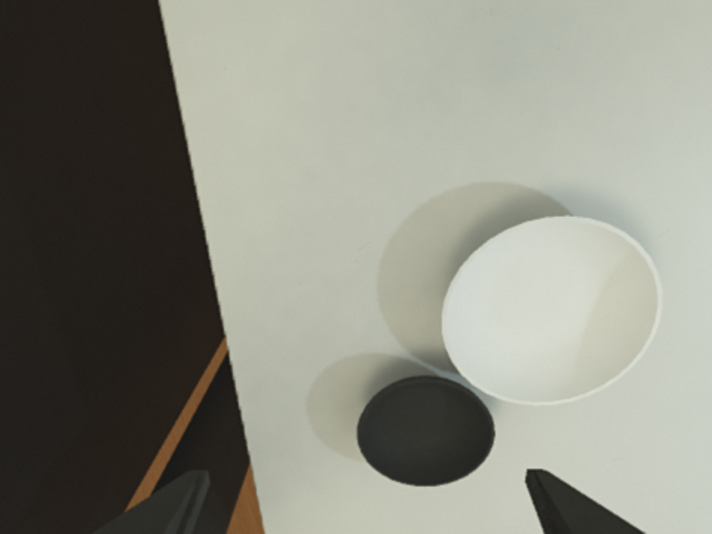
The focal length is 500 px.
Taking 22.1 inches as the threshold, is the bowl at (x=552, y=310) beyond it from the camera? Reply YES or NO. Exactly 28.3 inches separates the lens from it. YES.
